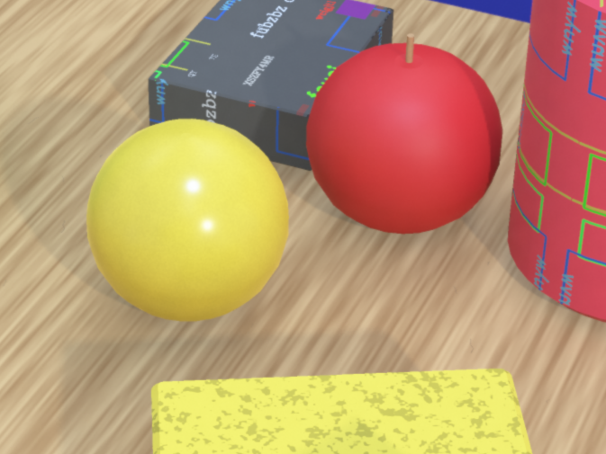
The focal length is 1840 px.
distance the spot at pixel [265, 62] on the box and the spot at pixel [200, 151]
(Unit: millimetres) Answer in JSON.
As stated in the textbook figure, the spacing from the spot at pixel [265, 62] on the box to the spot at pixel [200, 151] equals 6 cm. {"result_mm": 60}
